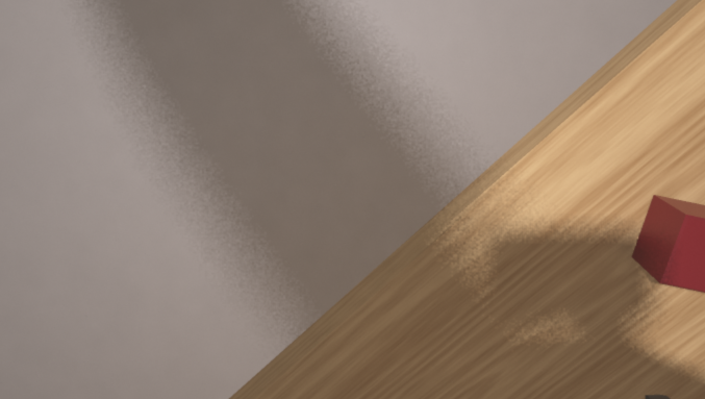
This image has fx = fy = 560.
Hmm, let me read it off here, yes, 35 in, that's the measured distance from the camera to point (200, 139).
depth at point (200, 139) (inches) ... 35
